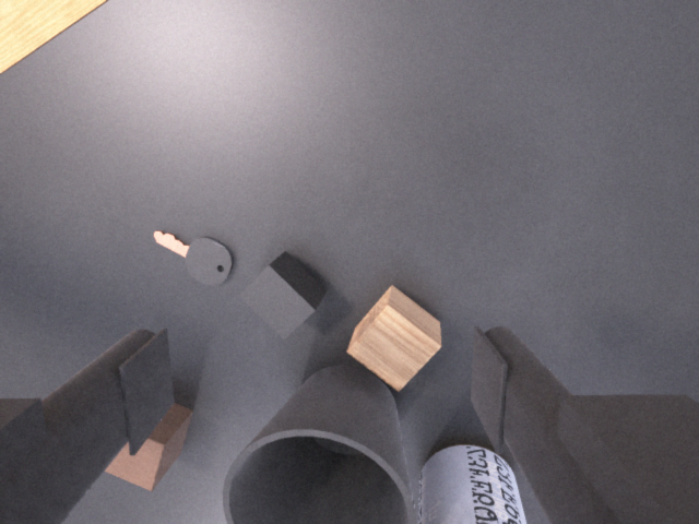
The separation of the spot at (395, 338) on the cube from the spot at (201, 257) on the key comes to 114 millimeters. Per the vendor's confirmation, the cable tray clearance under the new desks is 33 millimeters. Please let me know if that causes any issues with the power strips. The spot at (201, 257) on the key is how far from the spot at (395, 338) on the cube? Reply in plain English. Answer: 114 millimeters
